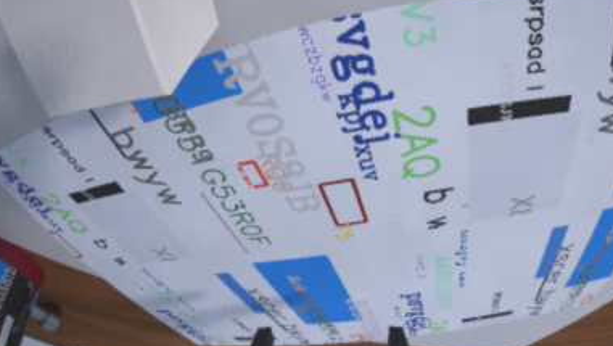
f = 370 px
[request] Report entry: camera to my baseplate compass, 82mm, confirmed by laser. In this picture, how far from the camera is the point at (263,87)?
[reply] 96mm.
